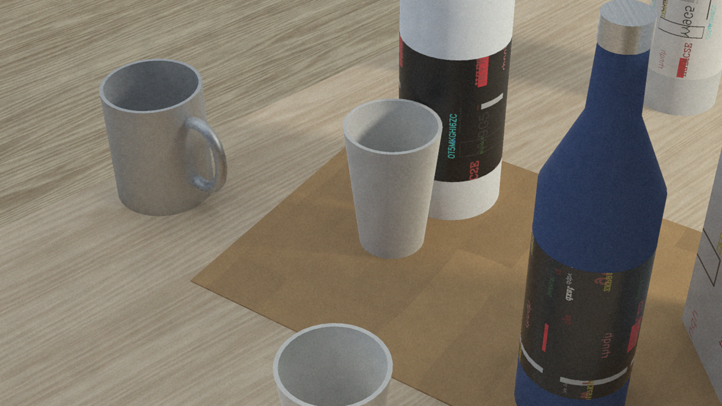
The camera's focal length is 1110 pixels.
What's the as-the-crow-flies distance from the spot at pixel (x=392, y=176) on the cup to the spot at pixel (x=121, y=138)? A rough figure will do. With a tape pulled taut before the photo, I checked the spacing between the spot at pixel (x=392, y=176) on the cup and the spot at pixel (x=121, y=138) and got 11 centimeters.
It's 11 centimeters.
